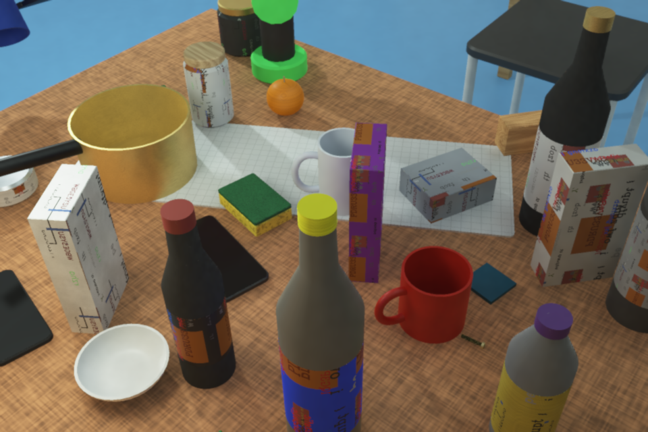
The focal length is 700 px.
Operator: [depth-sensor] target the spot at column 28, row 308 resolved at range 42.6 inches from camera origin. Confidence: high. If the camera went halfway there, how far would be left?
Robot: 21.3 inches.
